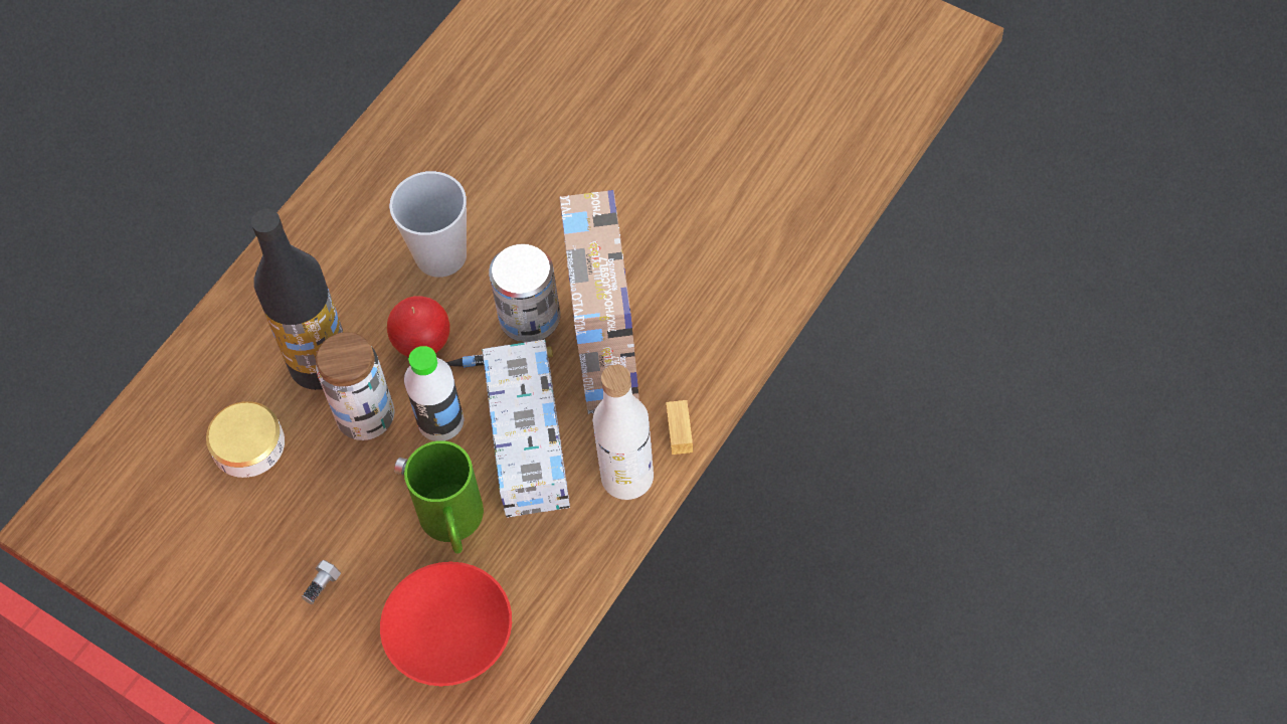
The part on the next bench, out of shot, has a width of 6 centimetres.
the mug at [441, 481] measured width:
7 centimetres
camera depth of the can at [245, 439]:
218 centimetres
